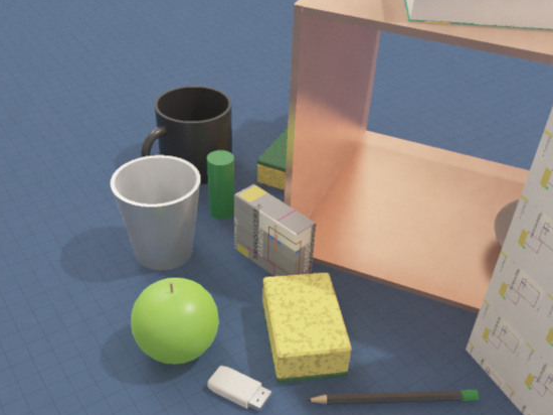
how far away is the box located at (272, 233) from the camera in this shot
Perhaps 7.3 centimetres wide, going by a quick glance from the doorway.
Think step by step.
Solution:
Real size ≈ 9.1 cm
Endpoints: (234, 212), (312, 260)
Size in pixels = √((312 − 234)² + (260 − 212)²) = 92 px
Focal length ≈ 630 px
Depth = focal length × real size / size in pixels = 630 × 9.1 / 92 = 62.3 cm
